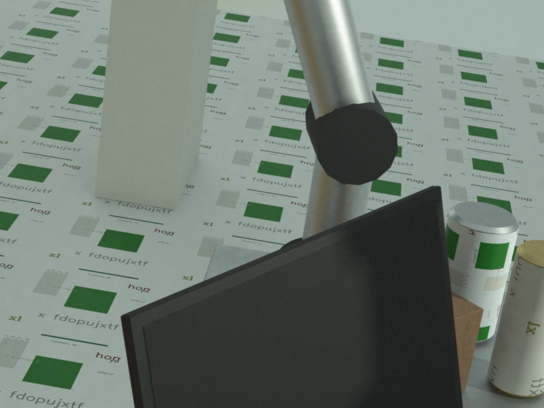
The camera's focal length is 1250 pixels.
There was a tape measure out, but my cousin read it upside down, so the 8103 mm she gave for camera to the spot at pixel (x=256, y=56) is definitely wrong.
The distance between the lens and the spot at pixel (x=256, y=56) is 4957 mm.
